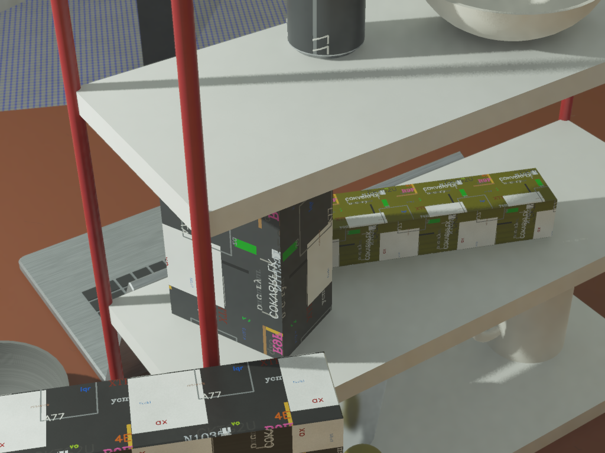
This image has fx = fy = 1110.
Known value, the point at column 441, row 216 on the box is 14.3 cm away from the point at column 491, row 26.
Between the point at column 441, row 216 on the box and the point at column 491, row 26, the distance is 14.3 cm.
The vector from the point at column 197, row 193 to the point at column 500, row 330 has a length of 41.5 cm.
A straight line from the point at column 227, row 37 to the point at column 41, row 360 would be 218.5 cm long.
